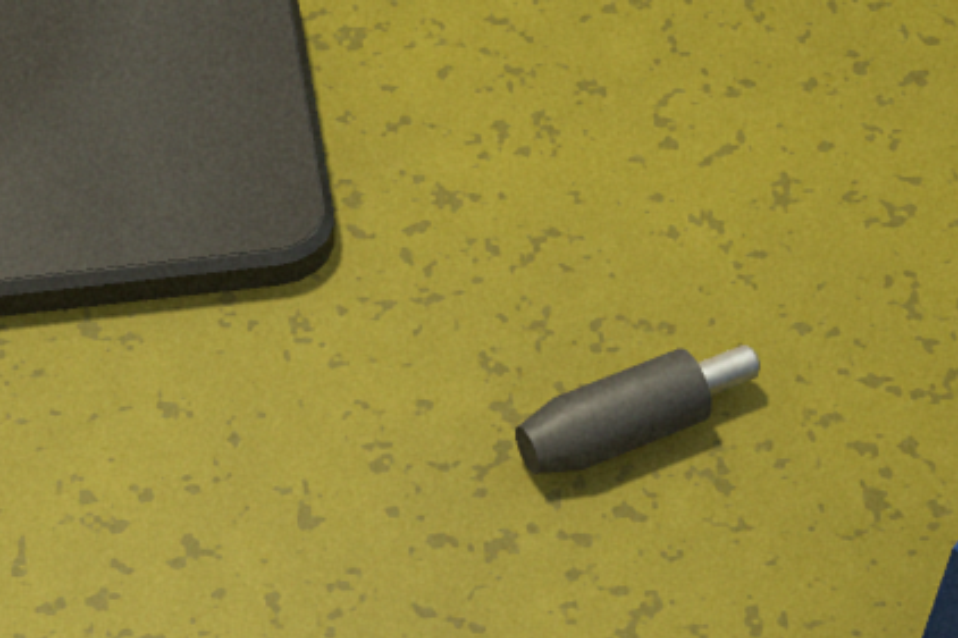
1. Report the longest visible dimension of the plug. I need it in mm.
40
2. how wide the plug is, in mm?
11
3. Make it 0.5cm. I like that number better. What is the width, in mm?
11
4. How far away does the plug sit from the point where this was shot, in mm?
346
